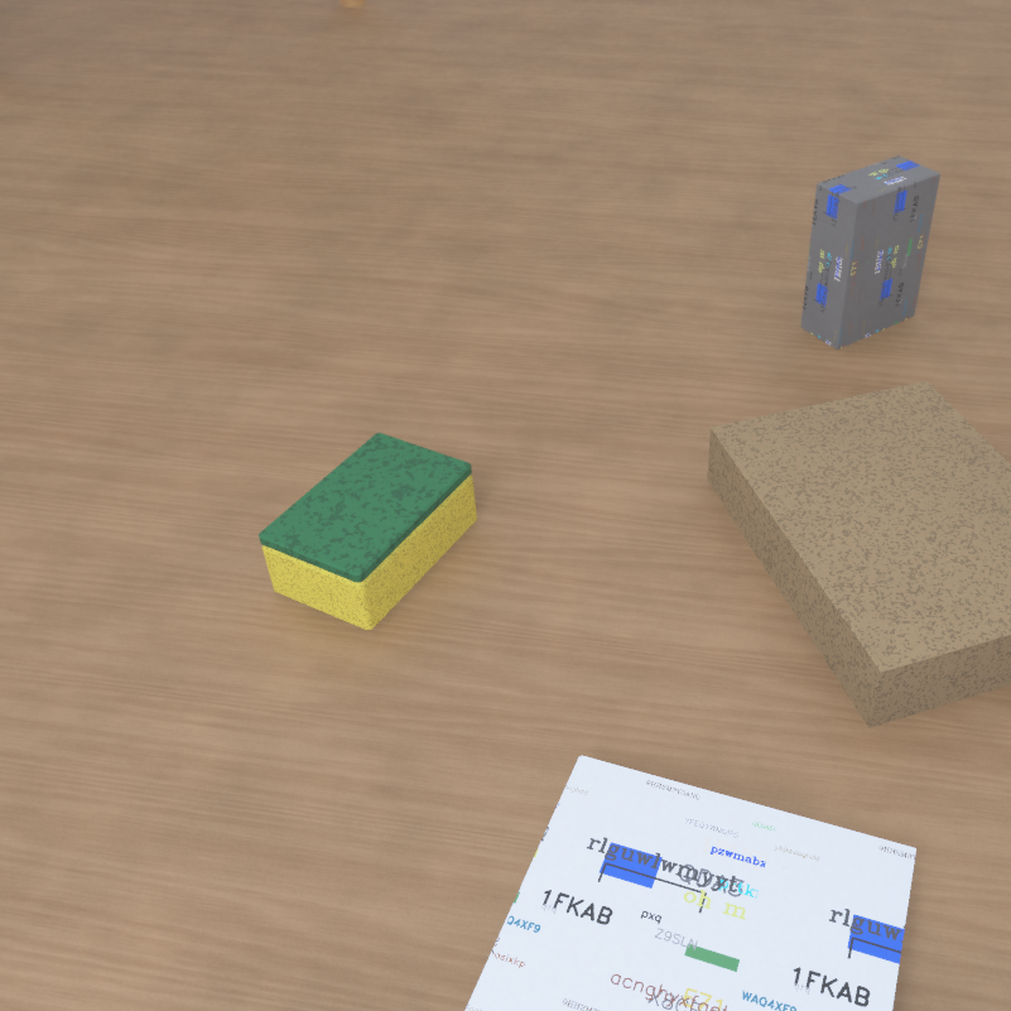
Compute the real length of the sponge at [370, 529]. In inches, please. 3.6
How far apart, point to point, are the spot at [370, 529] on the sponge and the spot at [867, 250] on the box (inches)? 12.8
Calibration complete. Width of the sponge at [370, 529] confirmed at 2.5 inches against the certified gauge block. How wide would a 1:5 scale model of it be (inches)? 0.5
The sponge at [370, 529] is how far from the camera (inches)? 19.1
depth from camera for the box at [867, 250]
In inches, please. 24.9
